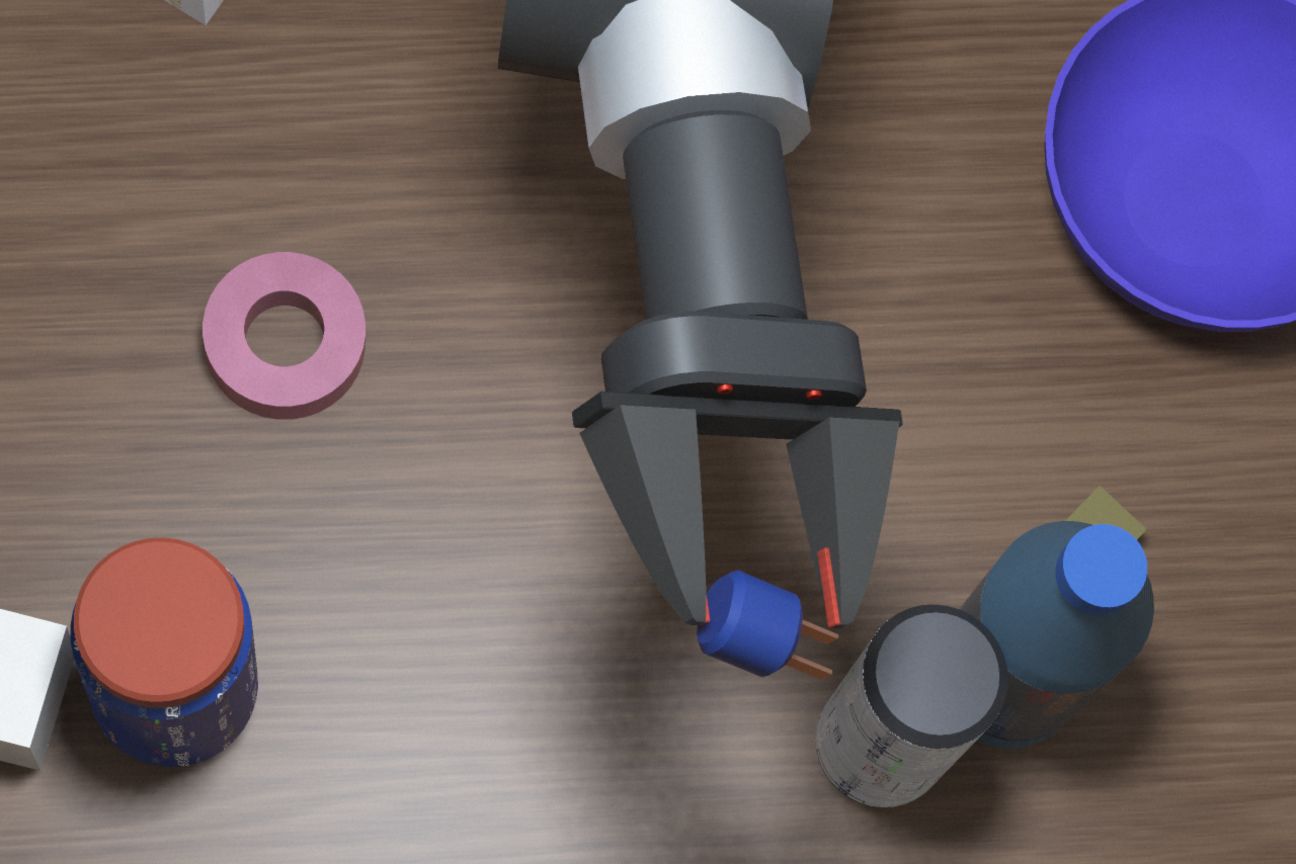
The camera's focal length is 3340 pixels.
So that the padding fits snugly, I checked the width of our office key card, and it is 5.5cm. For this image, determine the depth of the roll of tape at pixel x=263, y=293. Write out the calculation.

True span ≈ 6.4 cm
Edges: (203, 335), (365, 335)
Apparent span = 365 - 203 = 162 px
Depth = focal length * true span / apparent span = 3340 * 6.4 / 162 = 132.0 cm
